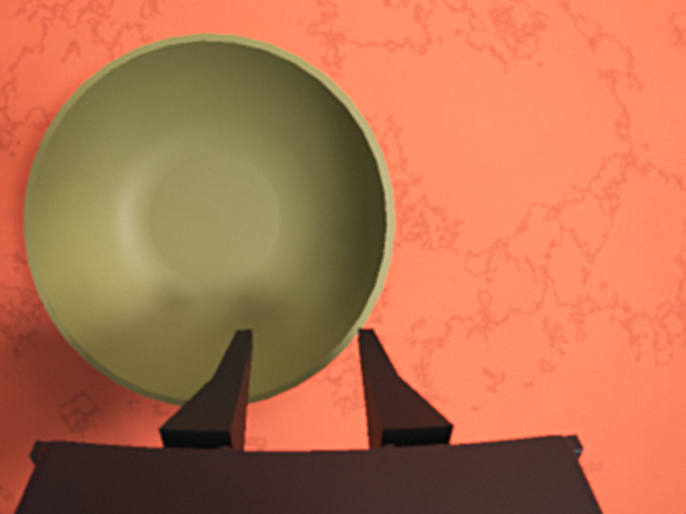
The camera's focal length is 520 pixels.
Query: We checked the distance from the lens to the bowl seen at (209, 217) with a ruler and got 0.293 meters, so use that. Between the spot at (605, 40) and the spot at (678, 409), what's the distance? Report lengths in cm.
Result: 29.1
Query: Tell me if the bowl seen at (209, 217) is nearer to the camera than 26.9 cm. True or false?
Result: False
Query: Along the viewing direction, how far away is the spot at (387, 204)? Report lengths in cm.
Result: 25.2
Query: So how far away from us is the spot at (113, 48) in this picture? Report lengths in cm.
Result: 27.8
